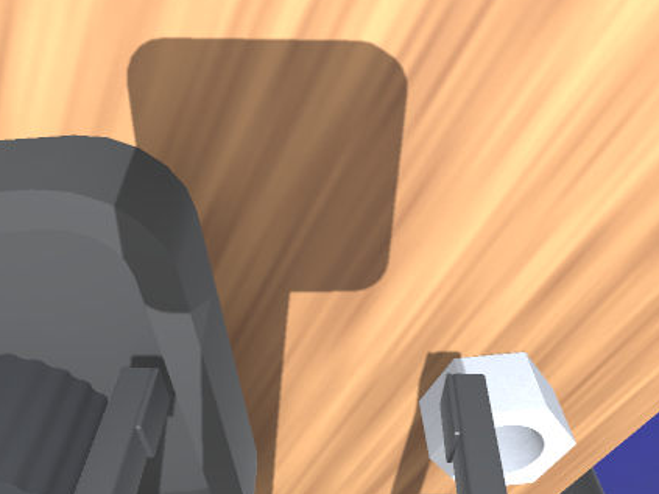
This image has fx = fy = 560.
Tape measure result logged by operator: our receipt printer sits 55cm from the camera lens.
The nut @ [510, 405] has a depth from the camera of 13.4cm.
